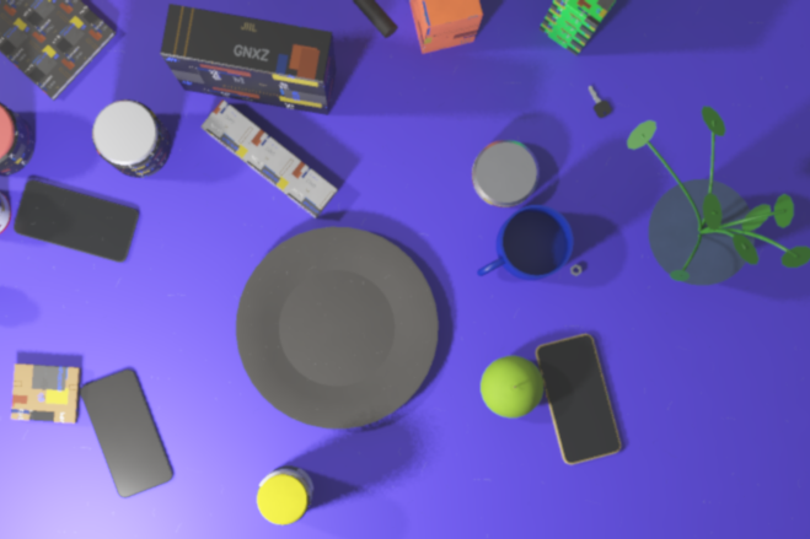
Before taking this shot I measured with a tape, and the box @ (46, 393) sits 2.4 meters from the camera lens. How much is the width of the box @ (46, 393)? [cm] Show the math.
Distance from the camera ~ 240.0 cm, as given
Endpoints: (12, 391), (78, 395)
Size in the image = sqrt((78 - 12)**2 + (395 - 391)**2) = 66 px
Focal length ~ 1900 px
Actual size = distance from the camera * size in the image / focal length = 240.0 * 66 / 1900 = 8.3 cm
